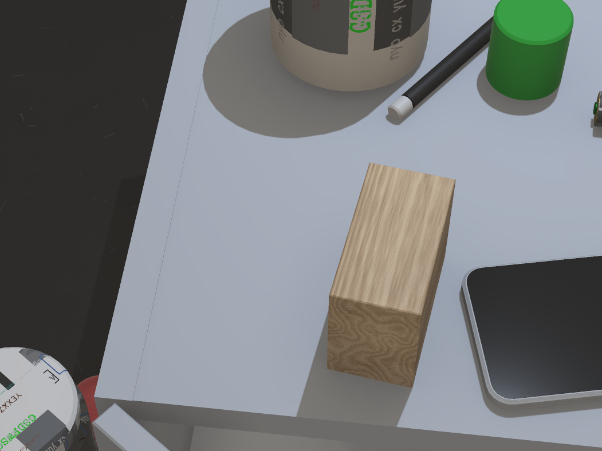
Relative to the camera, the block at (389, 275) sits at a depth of 22.9 inches.
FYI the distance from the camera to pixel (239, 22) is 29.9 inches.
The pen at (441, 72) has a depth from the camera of 28.5 inches.
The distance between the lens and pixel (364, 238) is 23.3 inches.
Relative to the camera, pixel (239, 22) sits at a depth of 29.9 inches.
